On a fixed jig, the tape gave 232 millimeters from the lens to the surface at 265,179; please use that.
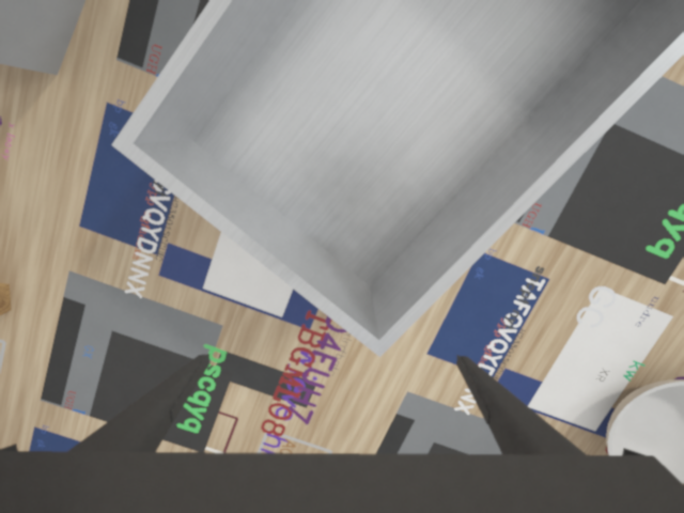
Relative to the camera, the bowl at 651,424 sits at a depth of 274 millimeters.
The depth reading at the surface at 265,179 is 232 millimeters.
